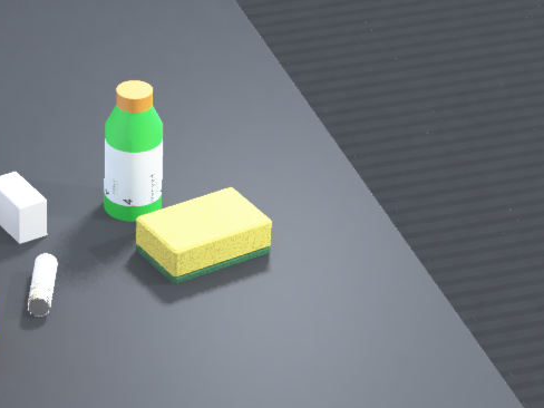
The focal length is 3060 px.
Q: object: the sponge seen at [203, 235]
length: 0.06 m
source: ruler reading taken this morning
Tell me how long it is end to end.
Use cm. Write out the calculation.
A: Actual span = 6.0 cm (from the question)
There's nothing to calculate: the length is 6.0 cm.
